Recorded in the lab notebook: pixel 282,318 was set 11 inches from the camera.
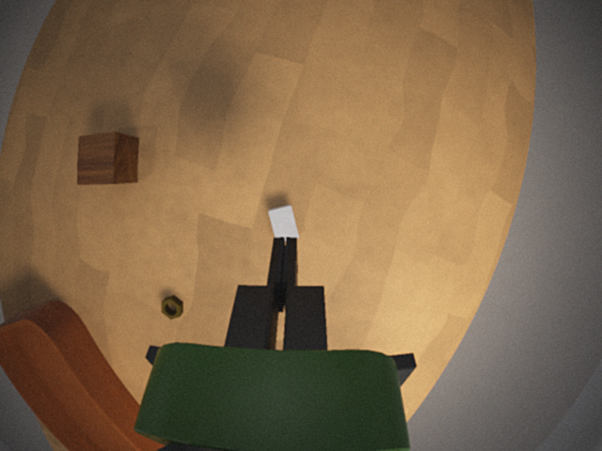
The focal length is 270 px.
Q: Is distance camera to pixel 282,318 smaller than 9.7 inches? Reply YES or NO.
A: NO
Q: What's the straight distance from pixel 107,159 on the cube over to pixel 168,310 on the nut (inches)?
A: I get 6.7 inches.
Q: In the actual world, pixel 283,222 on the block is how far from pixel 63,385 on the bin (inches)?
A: I get 19.3 inches.
